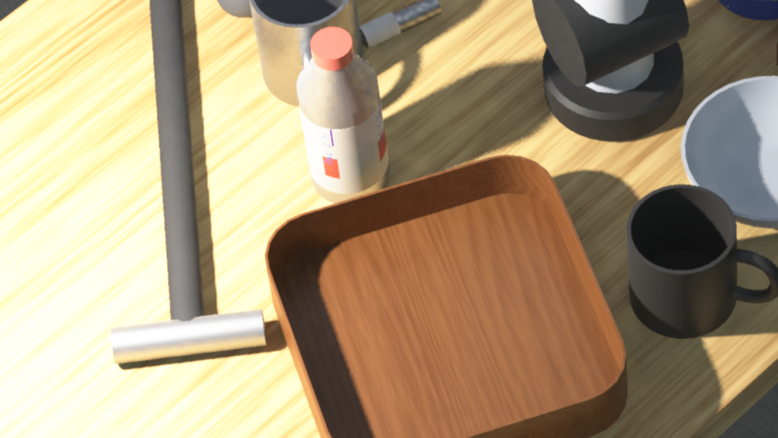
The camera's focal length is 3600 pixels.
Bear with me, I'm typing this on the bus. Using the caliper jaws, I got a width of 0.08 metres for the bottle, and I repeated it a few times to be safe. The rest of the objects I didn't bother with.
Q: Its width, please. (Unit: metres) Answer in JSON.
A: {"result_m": 0.08}
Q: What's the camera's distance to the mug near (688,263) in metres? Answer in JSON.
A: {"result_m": 3.64}
